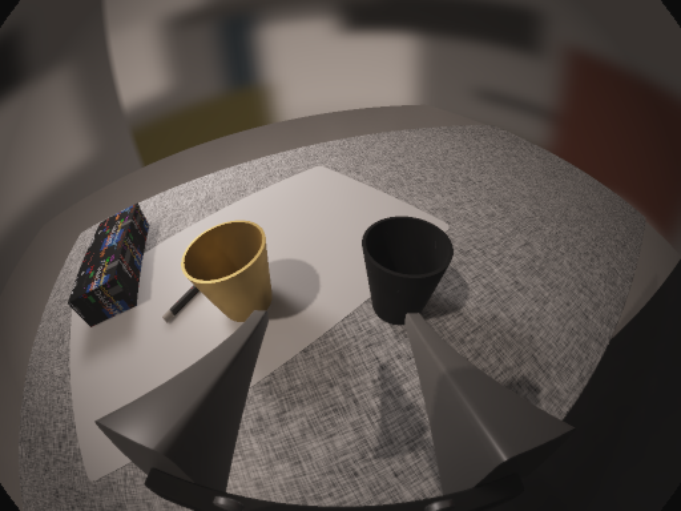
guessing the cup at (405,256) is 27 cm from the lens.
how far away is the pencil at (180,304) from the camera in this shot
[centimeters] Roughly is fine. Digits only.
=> 25
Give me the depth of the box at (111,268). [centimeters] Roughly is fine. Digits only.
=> 23
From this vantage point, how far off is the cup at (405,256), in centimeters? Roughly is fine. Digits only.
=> 24
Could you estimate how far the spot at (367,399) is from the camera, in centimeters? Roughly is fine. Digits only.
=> 18
